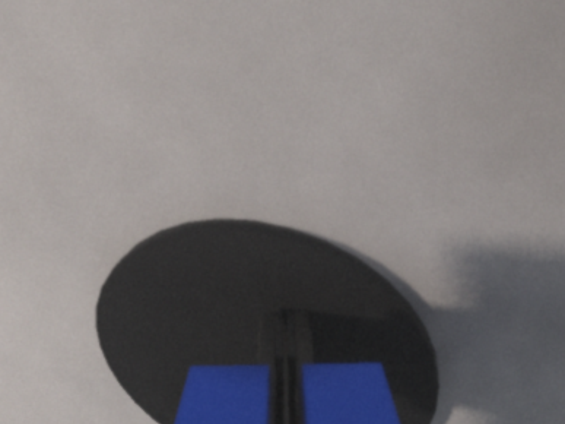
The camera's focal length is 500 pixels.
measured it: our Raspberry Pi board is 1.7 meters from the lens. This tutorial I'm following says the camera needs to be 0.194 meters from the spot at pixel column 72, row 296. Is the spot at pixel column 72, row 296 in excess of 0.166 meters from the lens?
No
